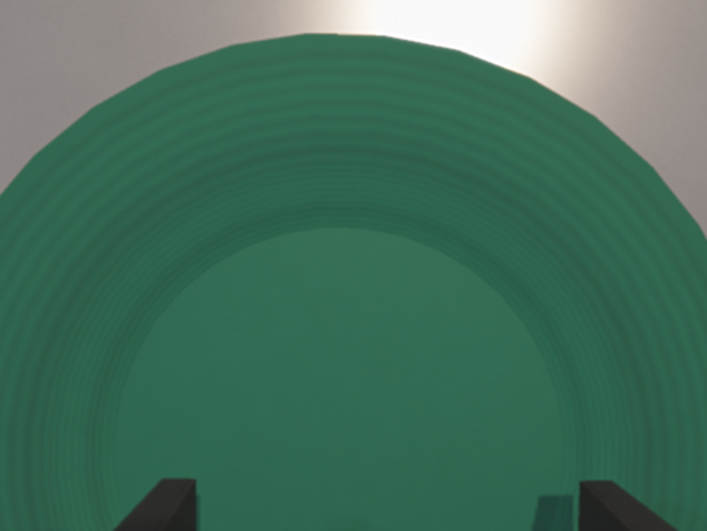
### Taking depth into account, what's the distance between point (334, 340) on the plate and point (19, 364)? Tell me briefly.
62 millimeters or so.

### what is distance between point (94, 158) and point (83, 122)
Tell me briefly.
My estimate is 7 millimeters.

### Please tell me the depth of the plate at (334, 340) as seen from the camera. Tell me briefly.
127 millimeters.

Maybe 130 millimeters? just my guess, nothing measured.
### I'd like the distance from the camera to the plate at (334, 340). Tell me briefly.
That's 127 millimeters.

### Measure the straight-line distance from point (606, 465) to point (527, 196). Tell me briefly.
I get 57 millimeters.

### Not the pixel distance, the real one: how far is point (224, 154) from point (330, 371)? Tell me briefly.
I'd say 49 millimeters.

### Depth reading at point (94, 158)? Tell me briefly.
118 millimeters from the camera.

